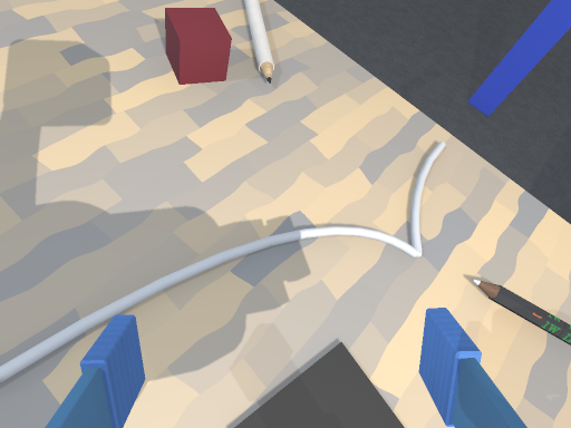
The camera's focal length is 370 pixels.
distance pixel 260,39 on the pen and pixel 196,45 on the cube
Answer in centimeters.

6.3 centimetres

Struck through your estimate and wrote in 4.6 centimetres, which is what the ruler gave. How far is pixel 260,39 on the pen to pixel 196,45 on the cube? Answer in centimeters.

4.6 centimetres

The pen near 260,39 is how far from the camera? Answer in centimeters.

19.1 centimetres

